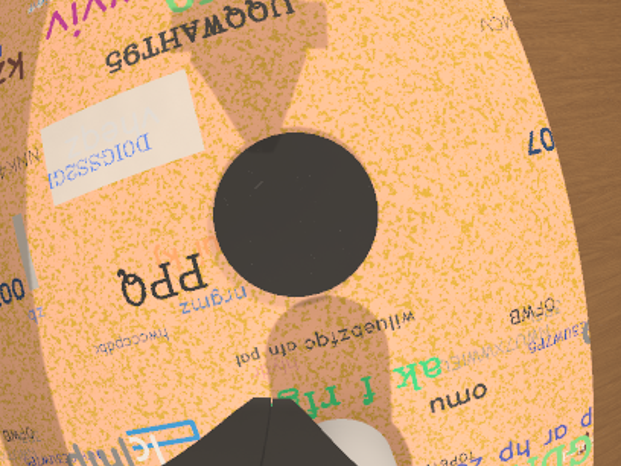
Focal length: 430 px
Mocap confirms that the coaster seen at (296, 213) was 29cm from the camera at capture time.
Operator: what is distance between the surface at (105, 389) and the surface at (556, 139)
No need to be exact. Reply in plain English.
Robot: 157cm
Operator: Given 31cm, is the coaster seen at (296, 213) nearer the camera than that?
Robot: yep
